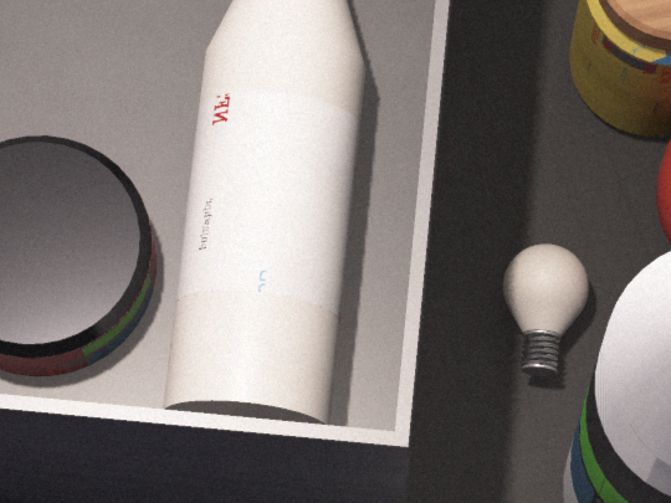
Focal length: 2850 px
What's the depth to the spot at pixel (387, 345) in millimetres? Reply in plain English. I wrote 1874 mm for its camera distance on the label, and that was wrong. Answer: Measured from the camera, the spot at pixel (387, 345) is 1059 mm away.
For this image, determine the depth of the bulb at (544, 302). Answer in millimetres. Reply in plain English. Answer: In camera coordinates, the bulb at (544, 302) has a depth of 1037 mm.
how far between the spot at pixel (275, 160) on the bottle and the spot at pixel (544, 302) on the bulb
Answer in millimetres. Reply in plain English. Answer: Between the spot at pixel (275, 160) on the bottle and the spot at pixel (544, 302) on the bulb, the distance is 112 mm.
